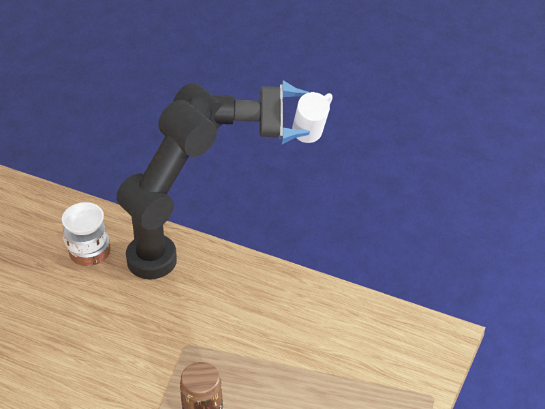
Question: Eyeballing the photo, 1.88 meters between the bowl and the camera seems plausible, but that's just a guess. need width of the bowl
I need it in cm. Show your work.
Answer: Distance from the camera ≈ 239.7 cm
Edge pixels: (62, 218), (103, 218)
Size in the image = 103 - 62 = 41 px
Focal length ≈ 1190 px
True size = distance from the camera · size in the image / focal length = 239.7 · 41 / 1190 = 8.3 cm
